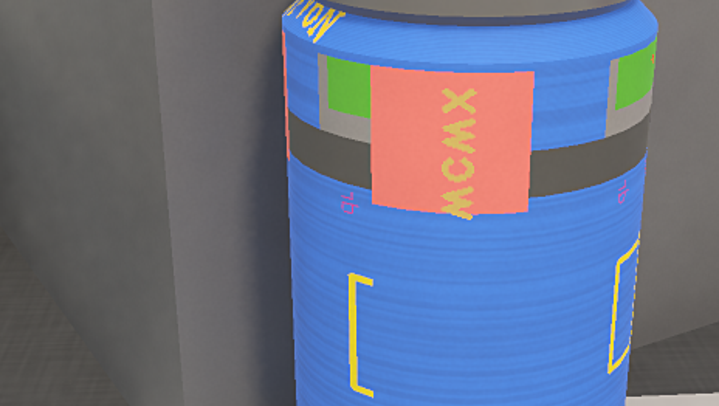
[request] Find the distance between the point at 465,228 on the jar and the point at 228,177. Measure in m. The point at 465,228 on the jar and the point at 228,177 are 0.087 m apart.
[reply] 0.087 m
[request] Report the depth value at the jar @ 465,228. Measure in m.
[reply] around 0.232 m
